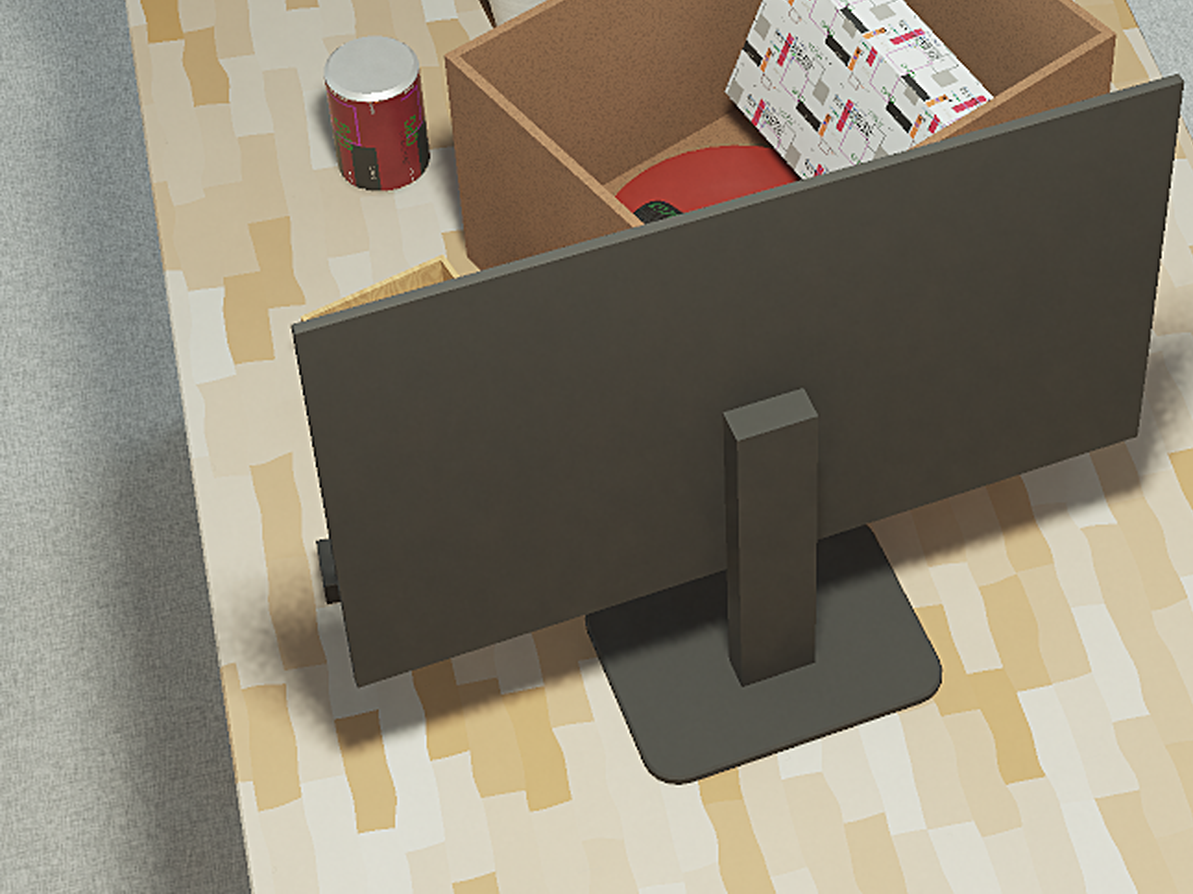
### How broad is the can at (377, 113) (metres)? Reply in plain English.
It measures about 0.07 m.

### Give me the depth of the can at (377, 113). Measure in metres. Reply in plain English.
It's 2.34 m away.

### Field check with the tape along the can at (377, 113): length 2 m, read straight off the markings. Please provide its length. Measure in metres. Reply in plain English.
About 0.13 m, going by the photo. Is 2 m a typo?

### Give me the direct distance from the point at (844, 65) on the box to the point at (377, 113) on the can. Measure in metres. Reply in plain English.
That's roughly 0.37 m.

